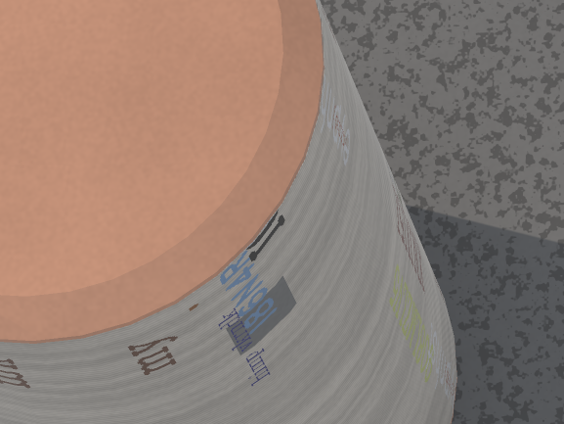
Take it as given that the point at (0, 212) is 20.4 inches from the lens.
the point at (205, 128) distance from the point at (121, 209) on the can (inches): 0.5
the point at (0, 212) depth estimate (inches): 20.4
